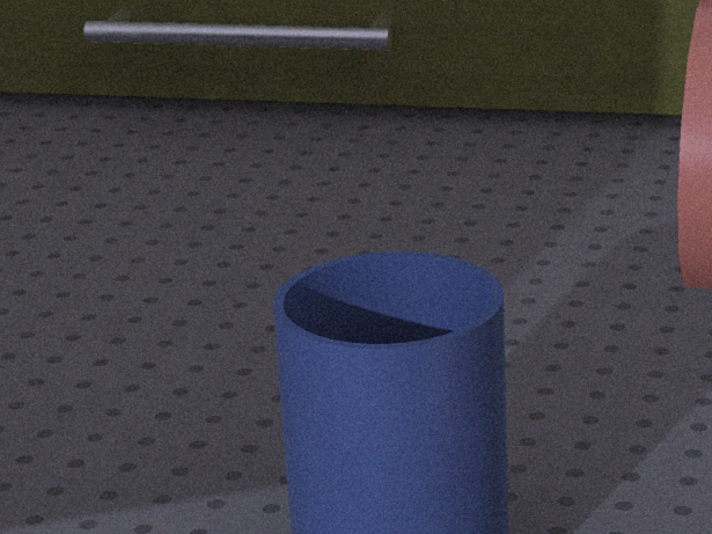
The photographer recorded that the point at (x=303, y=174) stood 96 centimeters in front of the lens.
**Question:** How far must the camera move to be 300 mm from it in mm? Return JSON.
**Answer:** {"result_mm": 660}

